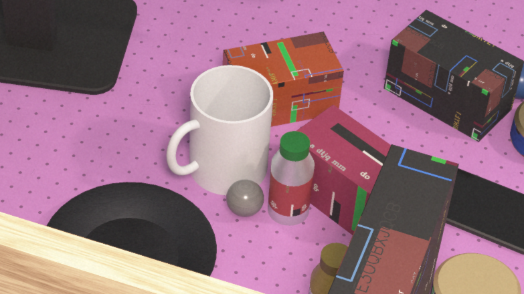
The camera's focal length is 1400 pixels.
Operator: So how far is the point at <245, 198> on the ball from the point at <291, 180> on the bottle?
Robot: ~0.06 metres
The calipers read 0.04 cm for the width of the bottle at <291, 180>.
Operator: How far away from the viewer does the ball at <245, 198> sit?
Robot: ~1.44 metres
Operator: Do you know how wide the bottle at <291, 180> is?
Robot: That 0.04 cm doesn't fit this picture. I'd estimate 0.04 metres.
